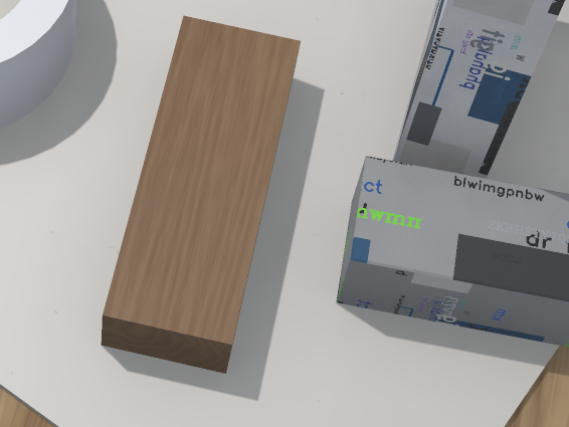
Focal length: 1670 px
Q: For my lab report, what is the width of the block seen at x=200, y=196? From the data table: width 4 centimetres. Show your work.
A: Physical span = 4.0 cm (as stated)
Answer: 4.0 cm
